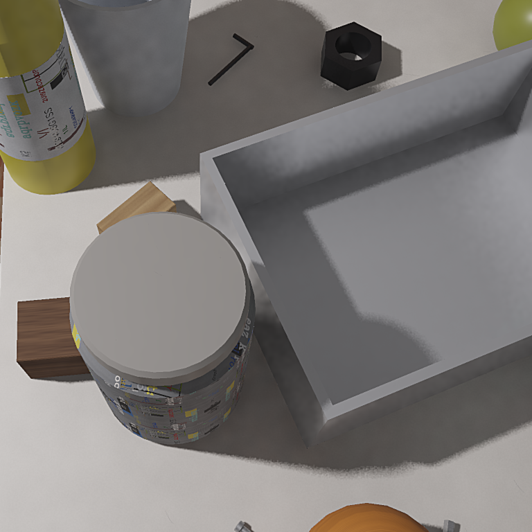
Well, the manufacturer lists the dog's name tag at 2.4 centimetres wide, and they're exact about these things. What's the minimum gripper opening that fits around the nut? 4.1 centimetres
